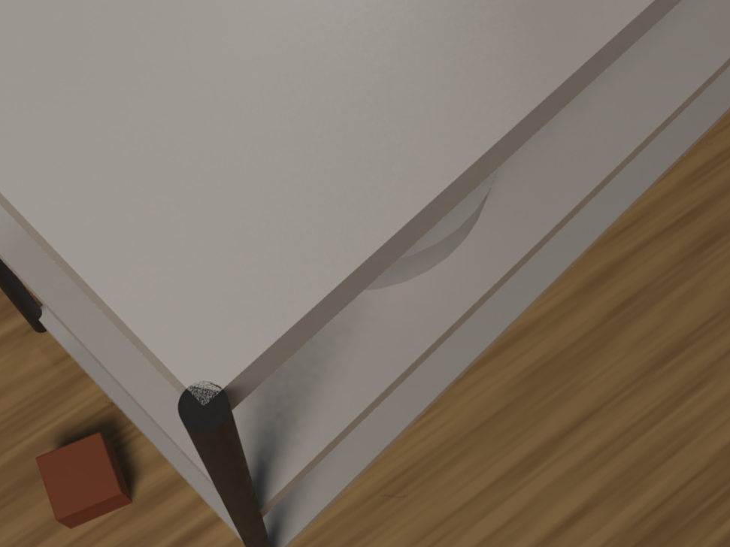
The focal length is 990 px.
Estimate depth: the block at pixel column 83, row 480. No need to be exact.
It's about 44 centimeters away.
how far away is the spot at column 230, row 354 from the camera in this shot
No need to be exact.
It's 17 centimeters away.
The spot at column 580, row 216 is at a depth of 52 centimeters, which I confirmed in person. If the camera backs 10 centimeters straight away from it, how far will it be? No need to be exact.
Going by the figure you gave, it's 62 centimeters.
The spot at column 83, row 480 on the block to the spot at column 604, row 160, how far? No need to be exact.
26 centimeters
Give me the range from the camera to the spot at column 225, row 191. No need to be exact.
19 centimeters from the camera.
